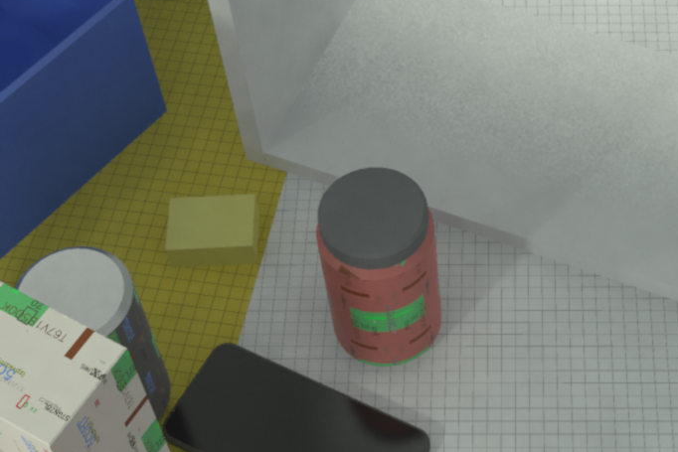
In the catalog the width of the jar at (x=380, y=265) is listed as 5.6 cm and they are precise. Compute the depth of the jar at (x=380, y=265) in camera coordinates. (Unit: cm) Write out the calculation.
True size: about 5.6 cm (your figure)
Endpoints: (324, 277), (436, 256)
Apparent size = sqrt((436 - 324)^2 + (277 - 256)^2) = 114 px
Focal length: about 1560 px
Distance from the camera = focal length * true size / apparent size = 1560 * 5.6 / 114 = 76.6 cm
